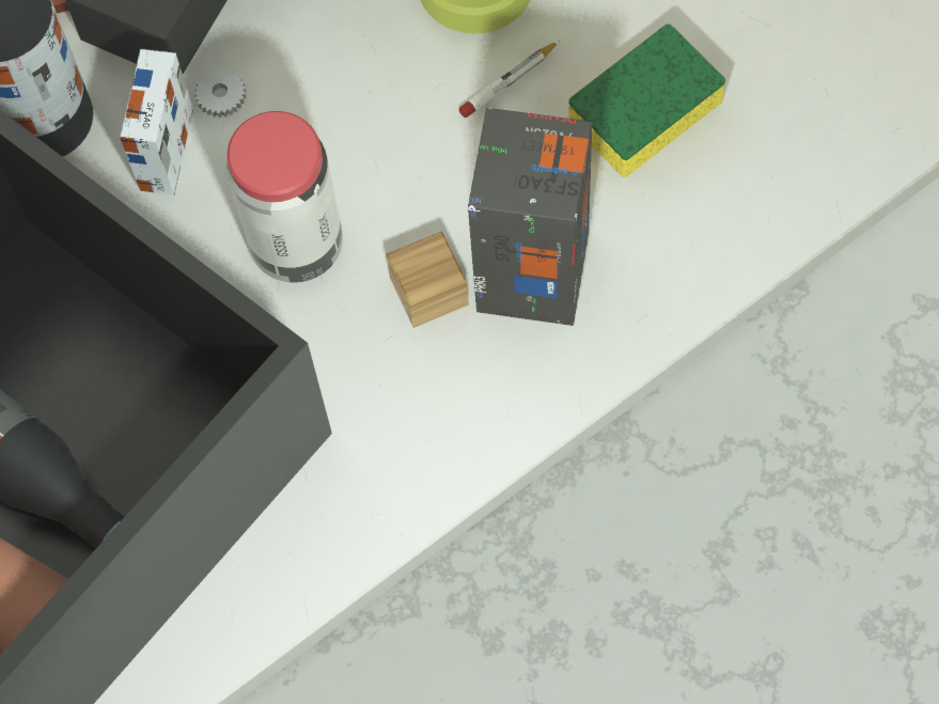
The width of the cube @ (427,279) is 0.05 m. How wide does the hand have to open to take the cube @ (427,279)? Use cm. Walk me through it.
True span = 5.0 cm (as stated)
So the width is 5.0 cm.
